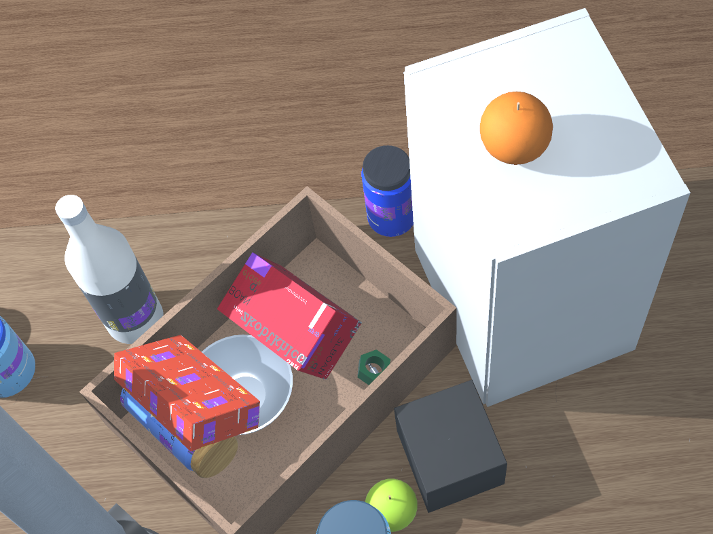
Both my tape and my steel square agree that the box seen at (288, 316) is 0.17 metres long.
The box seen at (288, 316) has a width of 0.09 metres.
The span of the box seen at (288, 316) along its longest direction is 0.17 metres.
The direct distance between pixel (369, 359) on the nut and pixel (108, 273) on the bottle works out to 0.35 metres.
